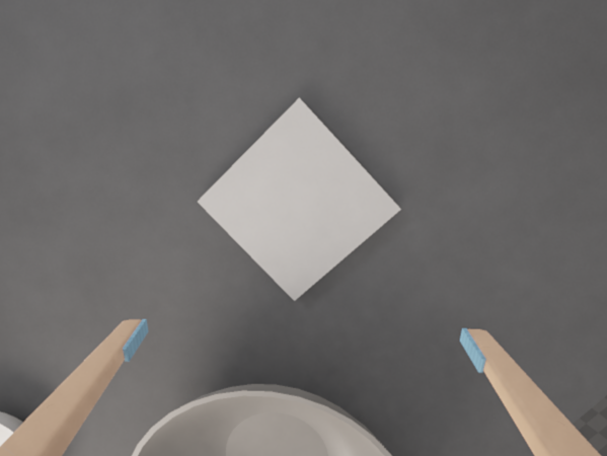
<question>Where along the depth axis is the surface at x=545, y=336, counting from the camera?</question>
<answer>0.225 m.</answer>
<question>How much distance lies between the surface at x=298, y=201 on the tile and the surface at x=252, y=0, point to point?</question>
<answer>0.11 m.</answer>
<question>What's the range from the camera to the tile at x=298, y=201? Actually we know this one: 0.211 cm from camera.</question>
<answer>It looks closer to 0.211 m, so I'd double-check that 0.211 cm.</answer>
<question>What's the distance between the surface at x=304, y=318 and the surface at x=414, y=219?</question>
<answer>0.091 m.</answer>
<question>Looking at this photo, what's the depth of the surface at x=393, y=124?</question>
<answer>0.205 m.</answer>
